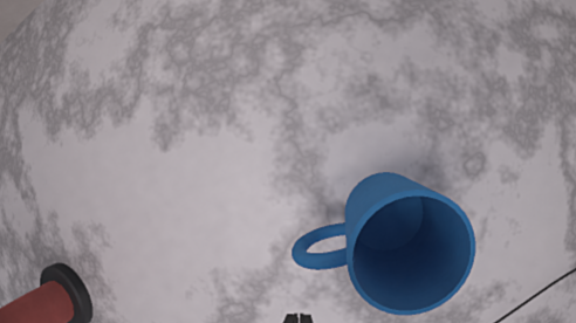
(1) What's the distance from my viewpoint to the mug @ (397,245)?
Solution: around 24.8 cm
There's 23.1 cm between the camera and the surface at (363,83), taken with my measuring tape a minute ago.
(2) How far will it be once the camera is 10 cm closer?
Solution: 13.1 cm
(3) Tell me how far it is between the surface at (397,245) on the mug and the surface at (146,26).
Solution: around 29.2 cm
